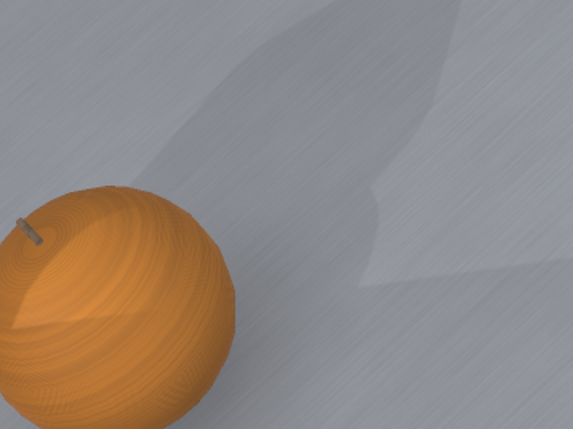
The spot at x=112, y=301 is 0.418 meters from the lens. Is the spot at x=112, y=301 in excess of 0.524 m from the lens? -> No.
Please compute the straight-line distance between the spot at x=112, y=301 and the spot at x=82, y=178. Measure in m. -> 0.135
